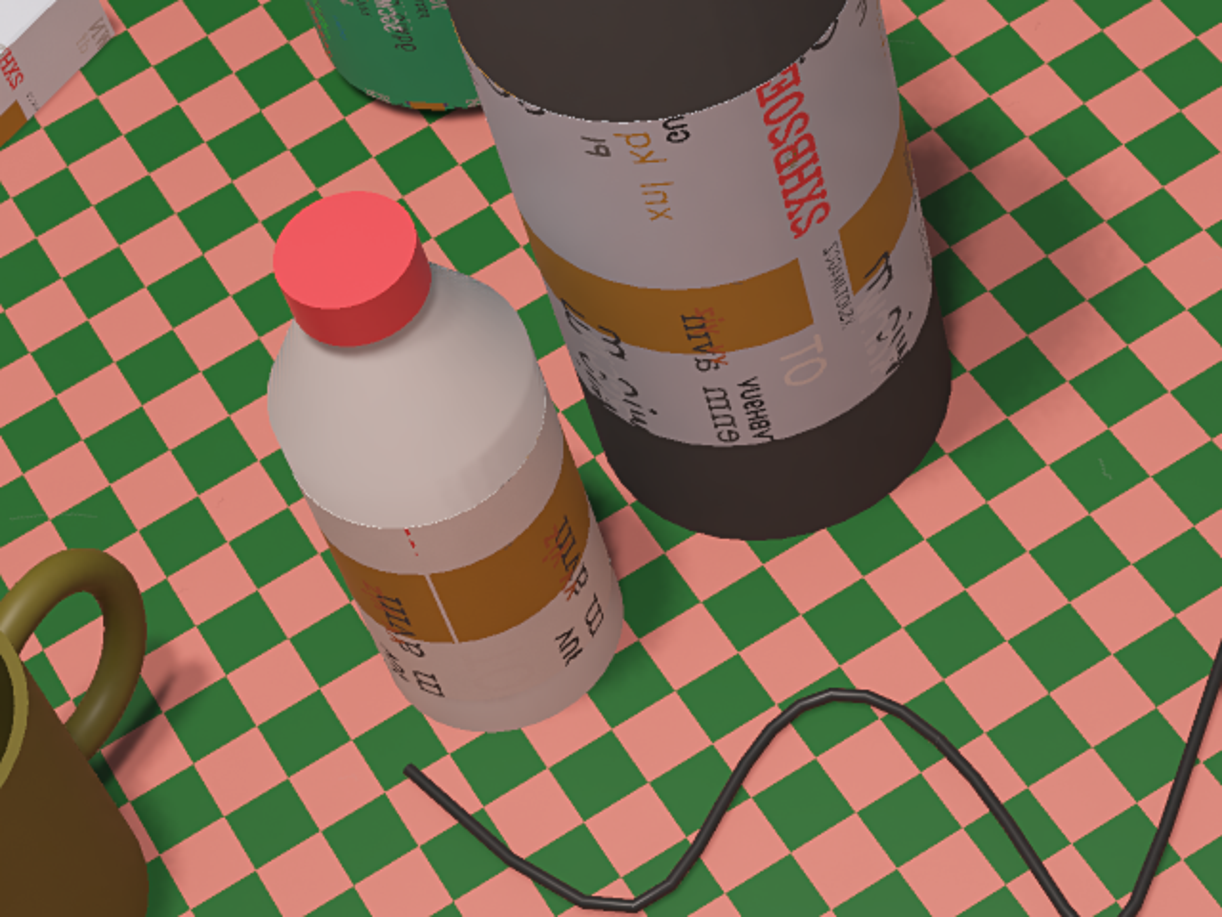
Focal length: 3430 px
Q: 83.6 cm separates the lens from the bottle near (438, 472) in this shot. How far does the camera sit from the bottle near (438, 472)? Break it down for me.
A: Depth ≈ 83.6 cm (given)
So the depth is 83.6 cm.
